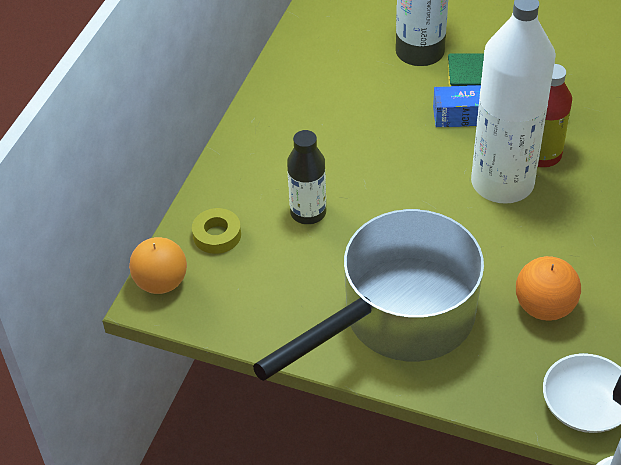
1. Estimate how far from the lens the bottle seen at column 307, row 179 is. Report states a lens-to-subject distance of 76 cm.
76 cm
